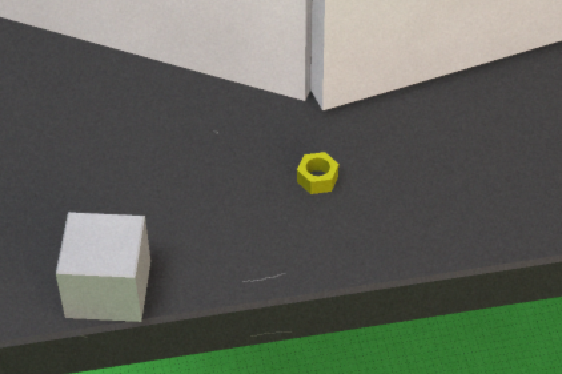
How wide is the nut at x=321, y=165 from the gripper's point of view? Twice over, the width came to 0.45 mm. It looks closer to 17 mm, so I'd double-check that 0.45 mm.
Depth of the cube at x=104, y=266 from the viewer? 579 mm.
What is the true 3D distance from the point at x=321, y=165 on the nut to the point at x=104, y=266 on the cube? 120 mm.
